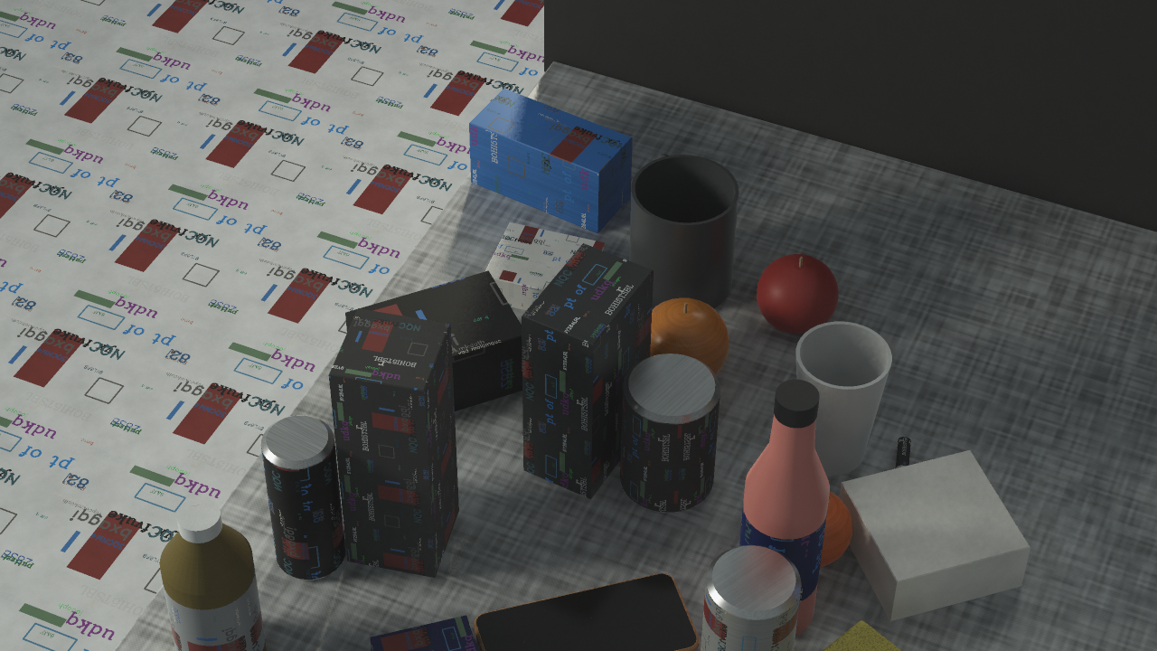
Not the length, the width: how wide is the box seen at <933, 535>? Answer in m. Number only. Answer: 0.12
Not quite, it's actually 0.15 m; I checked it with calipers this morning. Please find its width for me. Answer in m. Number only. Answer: 0.15
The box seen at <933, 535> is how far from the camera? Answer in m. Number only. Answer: 2.09
